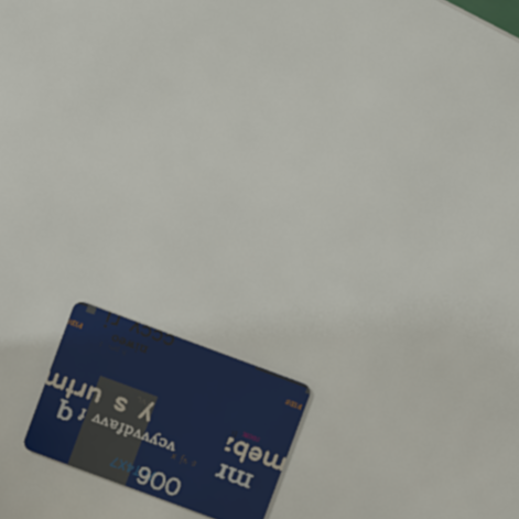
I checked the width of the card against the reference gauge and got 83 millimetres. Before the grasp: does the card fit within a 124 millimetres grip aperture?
Yes.
